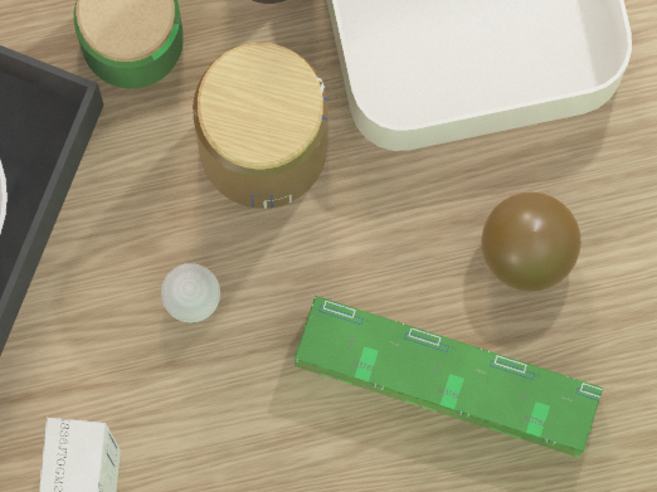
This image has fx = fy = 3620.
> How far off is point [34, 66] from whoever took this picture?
I'd say 240 centimetres.
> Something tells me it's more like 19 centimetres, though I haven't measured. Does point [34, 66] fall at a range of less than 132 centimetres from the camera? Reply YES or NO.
NO
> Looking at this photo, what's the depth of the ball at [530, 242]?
239 centimetres.
